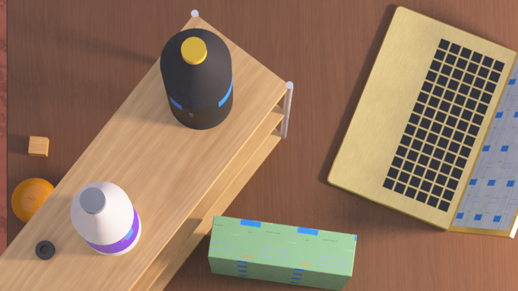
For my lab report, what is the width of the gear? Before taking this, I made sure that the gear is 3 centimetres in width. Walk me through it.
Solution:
Real span ≈ 3.0 cm, as given
Answer: 3.0 cm
